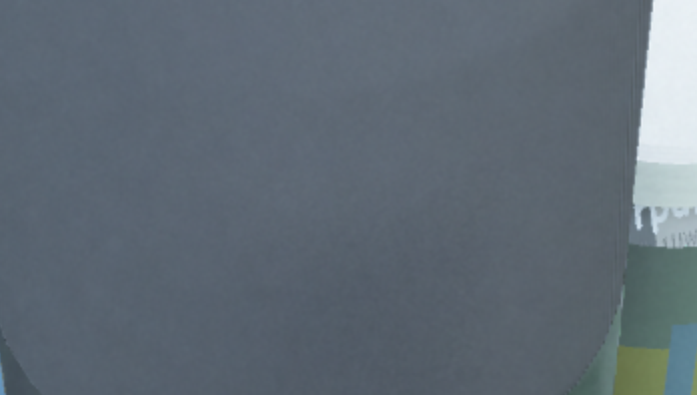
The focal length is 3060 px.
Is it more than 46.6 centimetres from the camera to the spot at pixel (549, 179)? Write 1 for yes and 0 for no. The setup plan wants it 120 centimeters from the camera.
0
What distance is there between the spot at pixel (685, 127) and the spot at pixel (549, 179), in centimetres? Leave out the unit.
14.3
